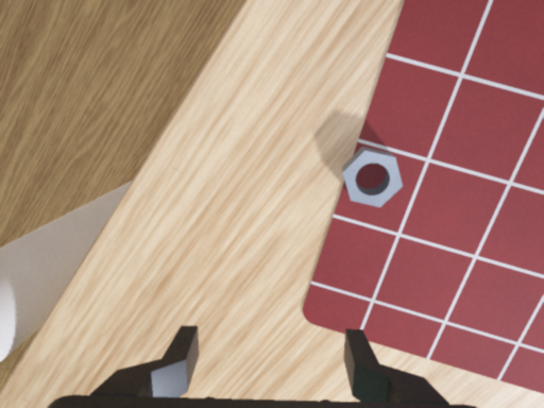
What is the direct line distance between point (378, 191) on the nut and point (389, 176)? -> approx 1.2 cm
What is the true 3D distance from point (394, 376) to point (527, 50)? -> About 20.3 cm, straight-line.
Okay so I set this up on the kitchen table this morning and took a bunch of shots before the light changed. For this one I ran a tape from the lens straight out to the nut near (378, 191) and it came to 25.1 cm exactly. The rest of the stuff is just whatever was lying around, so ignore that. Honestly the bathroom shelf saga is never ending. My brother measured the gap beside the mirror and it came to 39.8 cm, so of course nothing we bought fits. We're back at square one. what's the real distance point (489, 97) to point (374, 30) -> 7.9 cm
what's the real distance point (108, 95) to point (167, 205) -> It comes to 91.7 cm.
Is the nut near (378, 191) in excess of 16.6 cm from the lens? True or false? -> True
